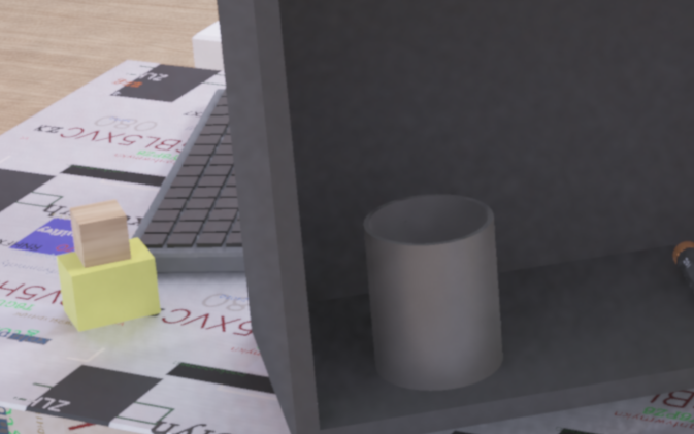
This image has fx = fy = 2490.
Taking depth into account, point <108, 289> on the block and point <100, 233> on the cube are 0.03m apart.
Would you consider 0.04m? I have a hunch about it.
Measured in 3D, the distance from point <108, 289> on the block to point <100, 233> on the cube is 0.03m.
